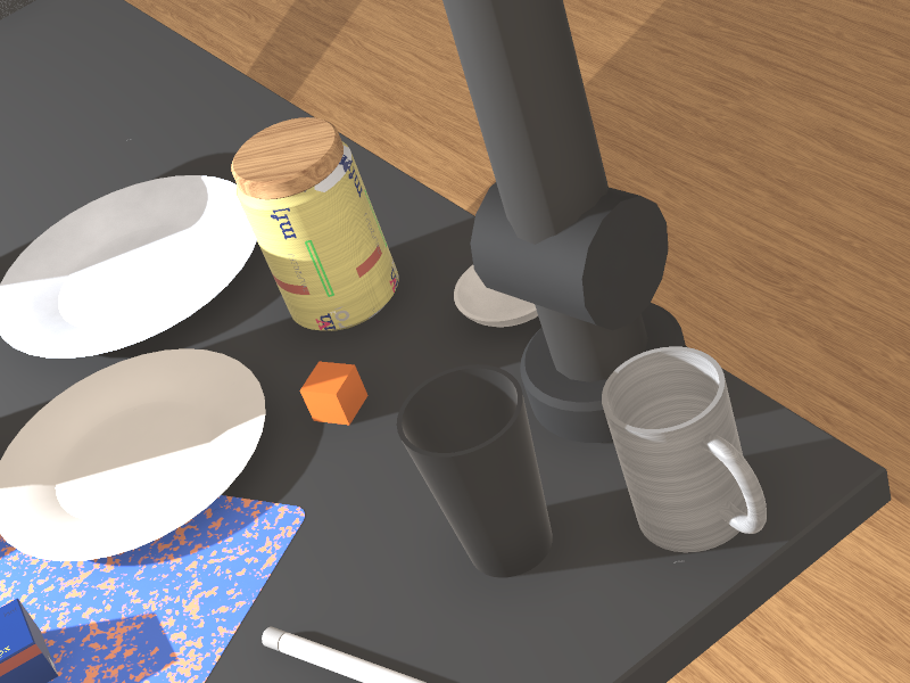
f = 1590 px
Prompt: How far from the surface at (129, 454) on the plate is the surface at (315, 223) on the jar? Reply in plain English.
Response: Estimated: 20.5cm.

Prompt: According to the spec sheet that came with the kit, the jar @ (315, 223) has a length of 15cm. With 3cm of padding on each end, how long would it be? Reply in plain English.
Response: Going by the figure you gave, it's 21cm.

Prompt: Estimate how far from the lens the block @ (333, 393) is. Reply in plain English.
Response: 103.6cm.

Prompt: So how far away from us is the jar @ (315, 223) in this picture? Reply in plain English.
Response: It's 106.8cm away.

